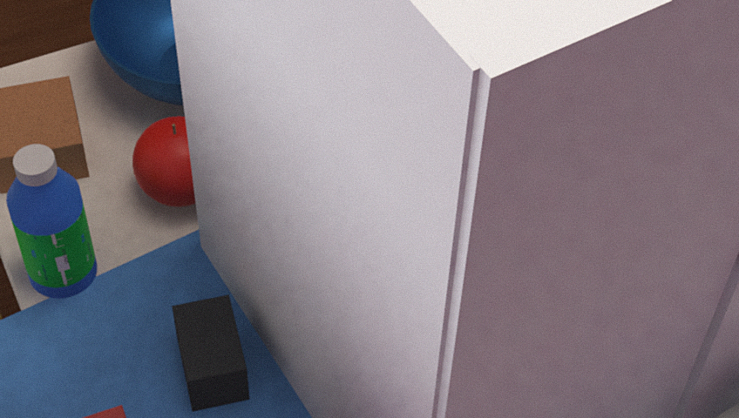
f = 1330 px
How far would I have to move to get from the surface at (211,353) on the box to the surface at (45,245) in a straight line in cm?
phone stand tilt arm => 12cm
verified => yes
15.4
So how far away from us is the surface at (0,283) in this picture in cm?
156.6
